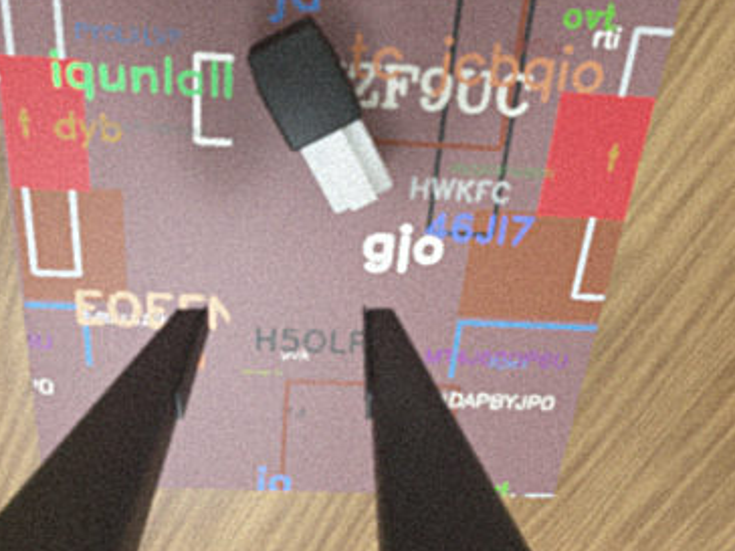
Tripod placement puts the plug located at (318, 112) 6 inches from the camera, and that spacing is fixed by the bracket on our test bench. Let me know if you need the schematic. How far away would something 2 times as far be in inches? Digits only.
12
